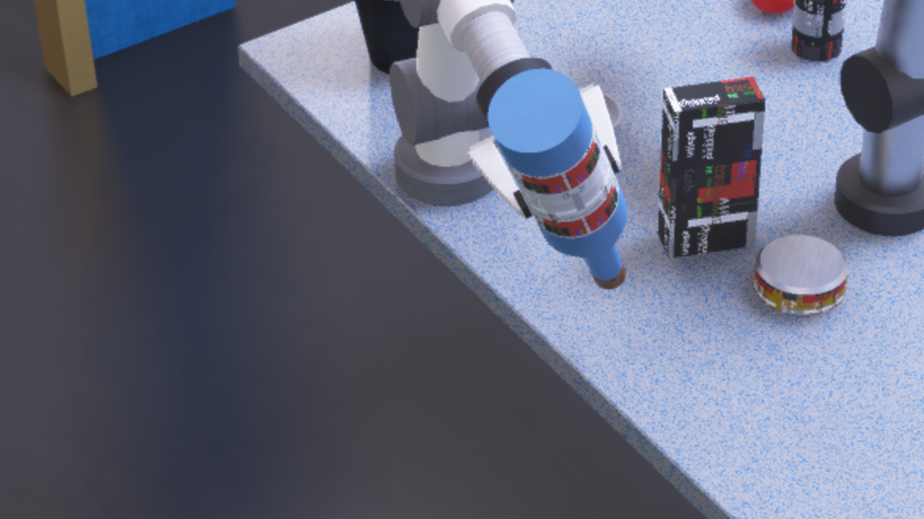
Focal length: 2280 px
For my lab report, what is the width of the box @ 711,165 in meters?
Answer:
~0.09 meters
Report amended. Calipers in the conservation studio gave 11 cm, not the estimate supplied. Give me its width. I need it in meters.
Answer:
0.11 meters
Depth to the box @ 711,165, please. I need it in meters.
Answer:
~2.48 meters
